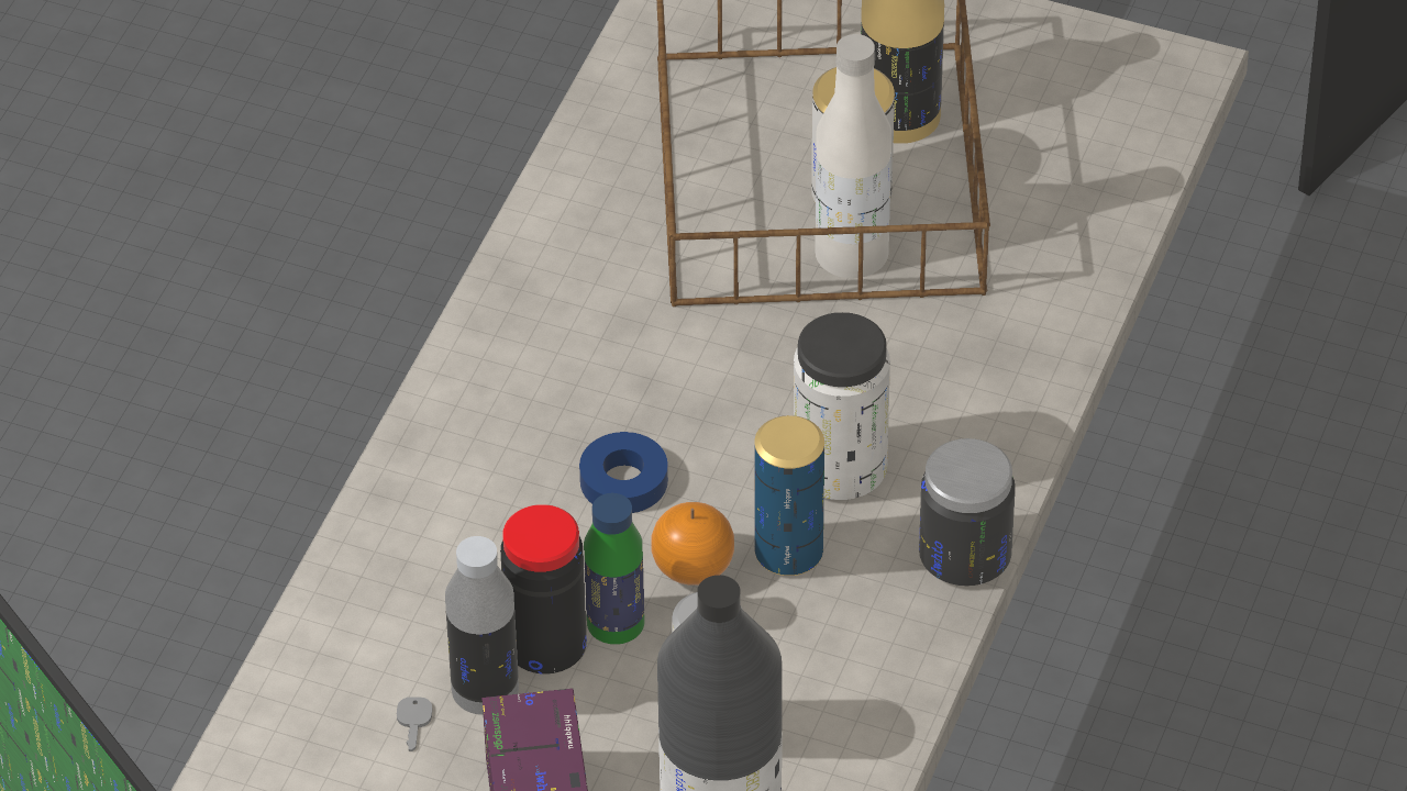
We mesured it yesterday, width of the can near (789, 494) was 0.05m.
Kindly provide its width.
0.05m
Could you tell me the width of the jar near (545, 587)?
0.05m
